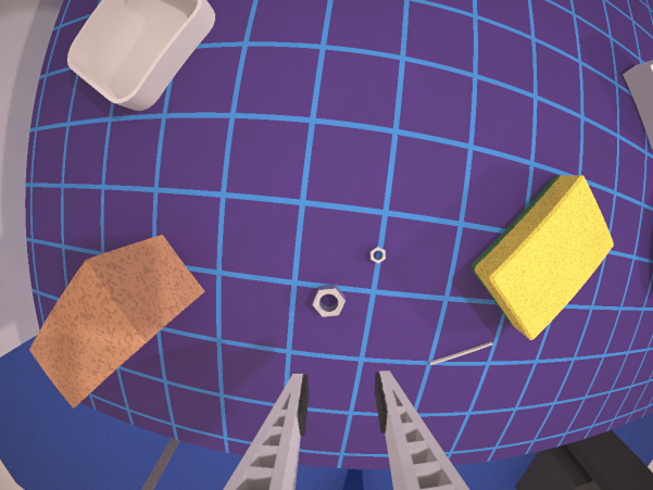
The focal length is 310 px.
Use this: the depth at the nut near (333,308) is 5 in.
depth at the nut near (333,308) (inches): 5
